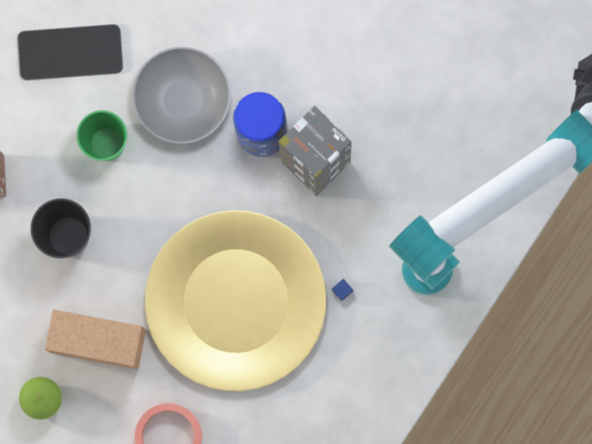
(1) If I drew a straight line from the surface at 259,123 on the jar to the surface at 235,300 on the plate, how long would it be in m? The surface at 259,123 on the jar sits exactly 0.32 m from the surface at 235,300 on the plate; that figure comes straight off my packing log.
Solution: 0.32 m
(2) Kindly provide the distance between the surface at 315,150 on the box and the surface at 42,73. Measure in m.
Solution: Approx. 0.54 m
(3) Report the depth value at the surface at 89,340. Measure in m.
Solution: Approx. 3.96 m
